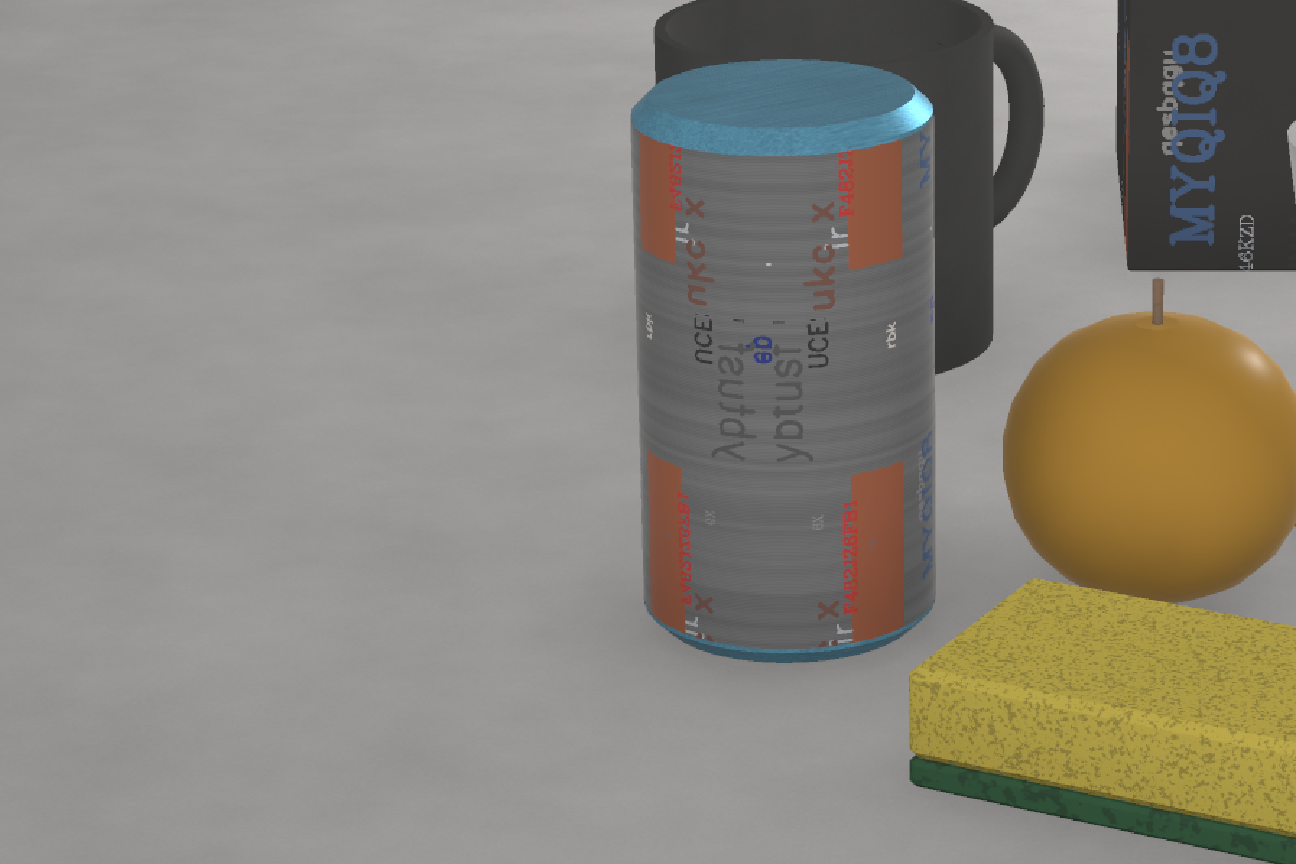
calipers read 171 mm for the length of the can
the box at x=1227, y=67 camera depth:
1458 mm
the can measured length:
171 mm
